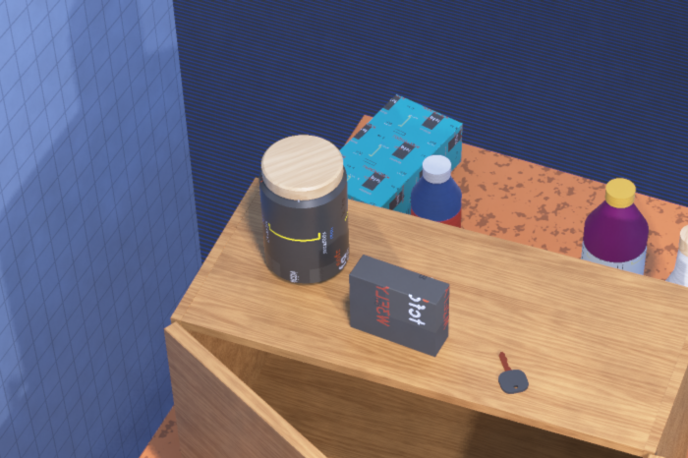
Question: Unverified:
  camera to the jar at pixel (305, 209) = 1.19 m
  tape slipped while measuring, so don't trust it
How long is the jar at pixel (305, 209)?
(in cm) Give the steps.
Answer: Distance ≈ 183.6 cm
Edges: (301, 136), (306, 282)
Size in the image = √((306 - 301)² + (282 - 136)²) = 146 px
Focal length ≈ 2020 px
Actual size = distance × size in the image / focal length = 183.6 × 146 / 2020 = 13.3 cm
